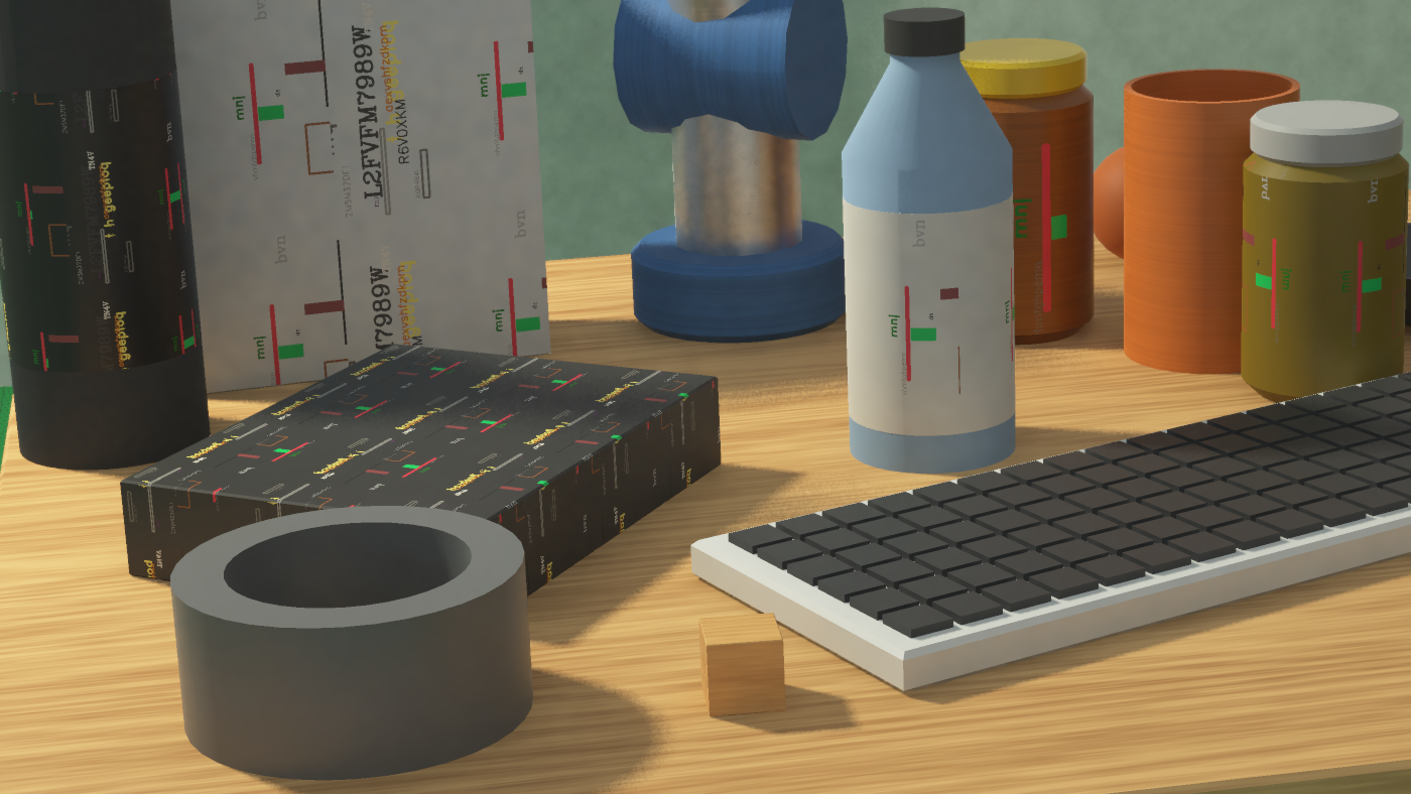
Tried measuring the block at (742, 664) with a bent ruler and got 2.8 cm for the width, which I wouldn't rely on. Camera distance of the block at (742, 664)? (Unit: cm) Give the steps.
Physical size ≈ 2.5 cm
Endpoints: (701, 667), (783, 661)
Size in the image = √((783 − 701)² + (667 − 661)²) = 82 px
Focal length ≈ 3020 px
Depth = focal length × physical size / size in the image = 3020 × 2.5 / 82 = 92.1 cm
